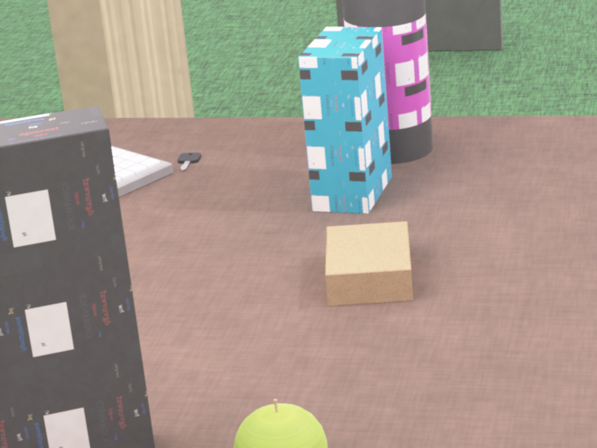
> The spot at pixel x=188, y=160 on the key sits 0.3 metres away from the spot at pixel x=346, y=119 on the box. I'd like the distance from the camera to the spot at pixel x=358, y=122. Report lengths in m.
1.729 metres
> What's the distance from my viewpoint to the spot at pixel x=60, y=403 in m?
1.283 metres
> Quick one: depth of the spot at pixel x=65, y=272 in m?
1.241 metres
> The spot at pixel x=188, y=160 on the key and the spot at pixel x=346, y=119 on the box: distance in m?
0.3 metres
